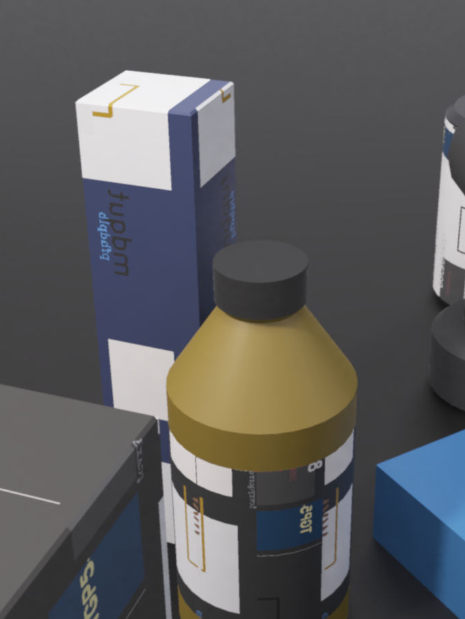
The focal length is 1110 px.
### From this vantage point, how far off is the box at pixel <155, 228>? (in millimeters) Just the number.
379

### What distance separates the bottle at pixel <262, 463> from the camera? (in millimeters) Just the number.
346

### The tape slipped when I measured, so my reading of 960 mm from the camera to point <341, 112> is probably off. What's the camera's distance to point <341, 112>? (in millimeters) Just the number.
907

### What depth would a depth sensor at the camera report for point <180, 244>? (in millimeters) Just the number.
378

